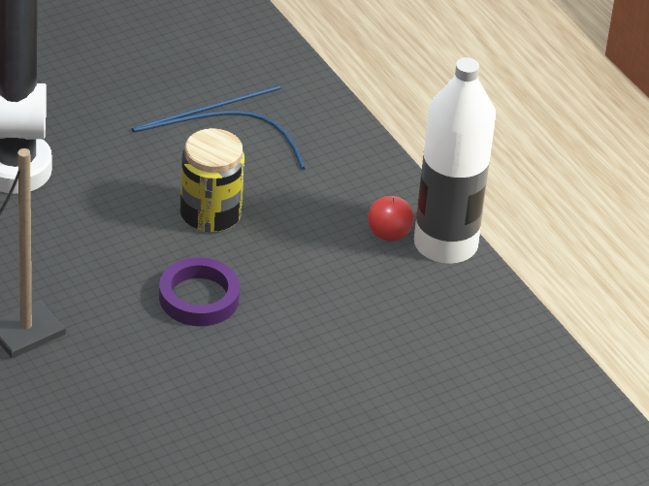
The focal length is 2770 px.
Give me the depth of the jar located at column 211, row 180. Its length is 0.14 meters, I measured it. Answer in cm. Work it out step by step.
Actual size ~ 14.0 cm (as stated)
Edges: (210, 231), (214, 129)
Size in pixels = sqrt((214 - 210)**2 + (231 - 129)**2) = 102 px
Distance from the camera = focal length * actual size / size in pixels = 2770 * 14.0 / 102 = 380.2 cm
